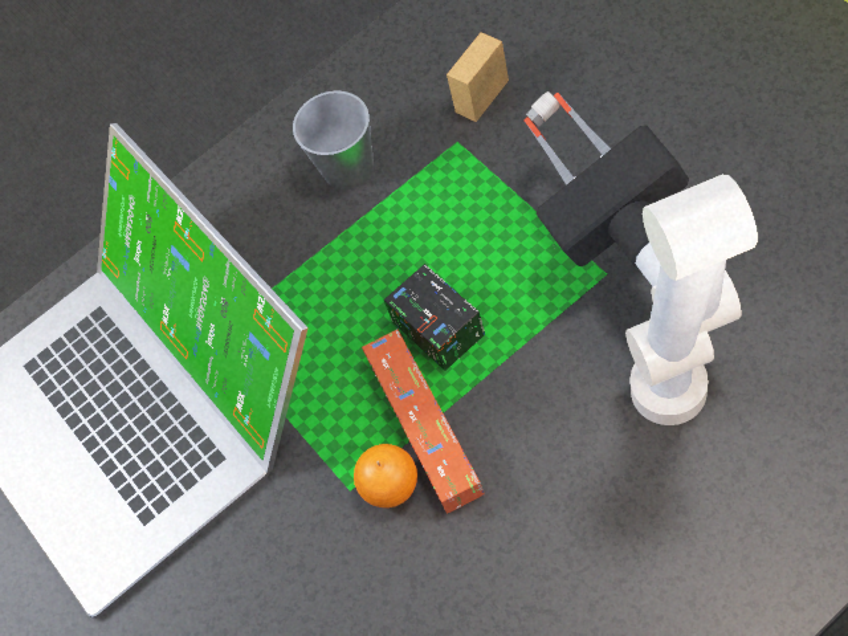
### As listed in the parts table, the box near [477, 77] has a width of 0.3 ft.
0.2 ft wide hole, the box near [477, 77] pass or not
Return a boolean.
False

